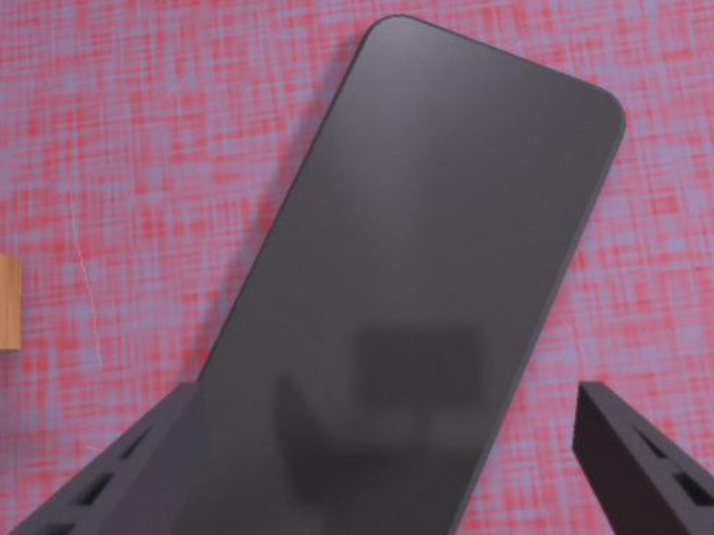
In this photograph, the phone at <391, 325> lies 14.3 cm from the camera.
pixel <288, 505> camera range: 13.8 cm
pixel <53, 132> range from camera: 17.2 cm
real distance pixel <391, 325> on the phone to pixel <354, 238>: 2.5 cm
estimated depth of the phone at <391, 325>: 14.3 cm
